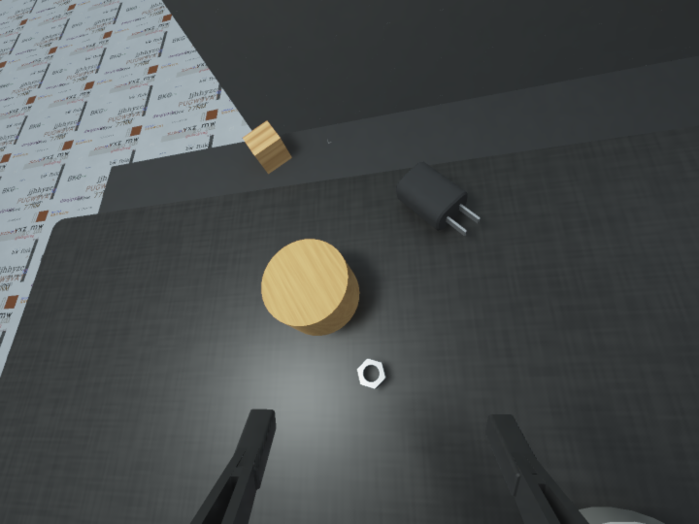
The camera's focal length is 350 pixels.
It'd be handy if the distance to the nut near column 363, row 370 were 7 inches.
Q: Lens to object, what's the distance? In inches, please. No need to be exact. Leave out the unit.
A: 9
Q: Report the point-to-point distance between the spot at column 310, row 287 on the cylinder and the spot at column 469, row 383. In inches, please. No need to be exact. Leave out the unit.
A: 5
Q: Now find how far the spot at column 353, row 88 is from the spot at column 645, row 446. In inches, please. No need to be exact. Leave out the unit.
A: 25
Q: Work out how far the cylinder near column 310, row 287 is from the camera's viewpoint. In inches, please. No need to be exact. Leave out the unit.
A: 9
